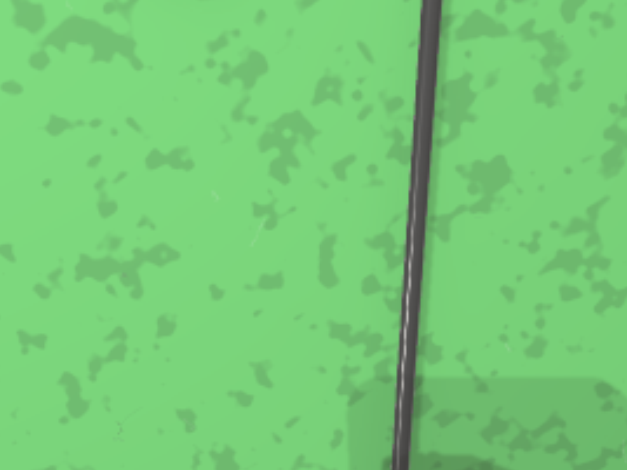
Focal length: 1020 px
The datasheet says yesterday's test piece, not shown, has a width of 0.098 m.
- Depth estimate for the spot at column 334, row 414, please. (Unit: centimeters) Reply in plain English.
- Around 20.4 cm.
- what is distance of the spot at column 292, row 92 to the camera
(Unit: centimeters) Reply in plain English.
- That's 18 cm.
